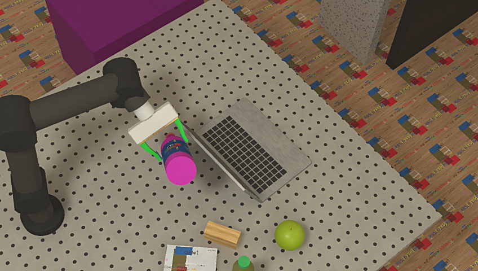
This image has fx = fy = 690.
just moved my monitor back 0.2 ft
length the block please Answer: 0.3 ft end to end.
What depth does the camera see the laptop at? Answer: Looks like 6.8 ft.
